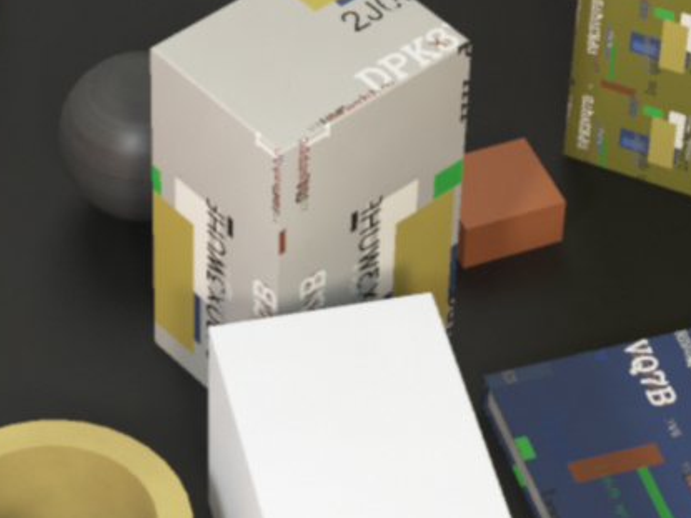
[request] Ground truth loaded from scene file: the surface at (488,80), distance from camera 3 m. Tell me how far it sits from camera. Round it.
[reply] 3 m
